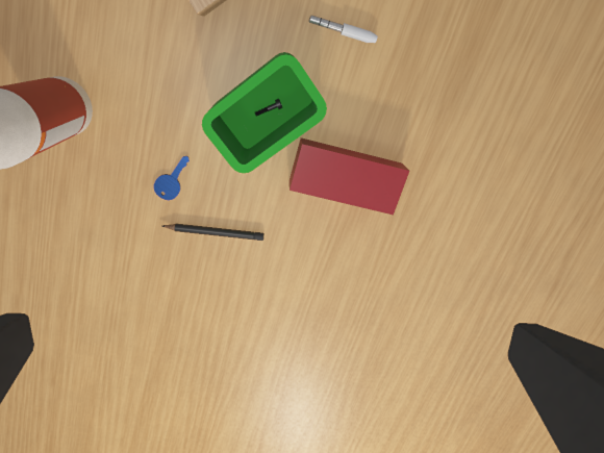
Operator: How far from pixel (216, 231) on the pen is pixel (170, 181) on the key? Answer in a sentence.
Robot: Taking depth into account, pixel (170, 181) on the key and pixel (216, 231) on the pen are 6.7 cm apart.
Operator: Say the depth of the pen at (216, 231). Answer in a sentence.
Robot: Measured from the camera, the pen at (216, 231) is 46.3 cm away.
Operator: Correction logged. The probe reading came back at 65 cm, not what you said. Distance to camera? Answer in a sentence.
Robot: The distance from the camera to the pen at (216, 231) is 65 cm.
